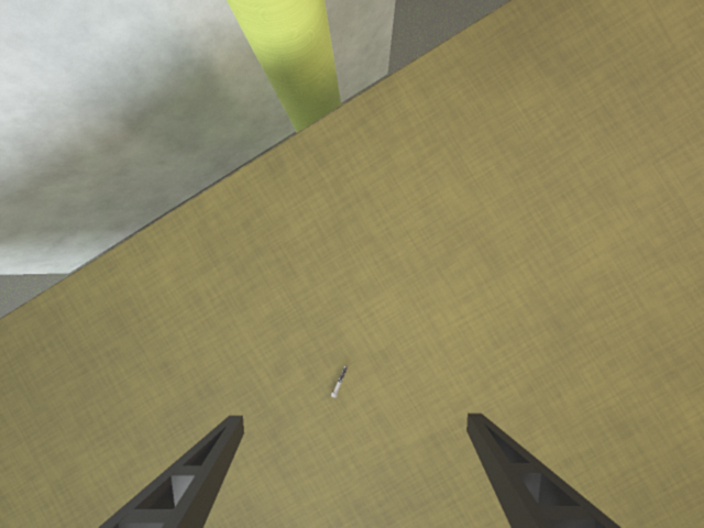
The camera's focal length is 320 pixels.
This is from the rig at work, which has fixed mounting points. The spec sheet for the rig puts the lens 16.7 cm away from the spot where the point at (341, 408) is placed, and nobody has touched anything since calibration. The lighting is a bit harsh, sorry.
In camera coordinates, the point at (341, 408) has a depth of 16.7 cm.
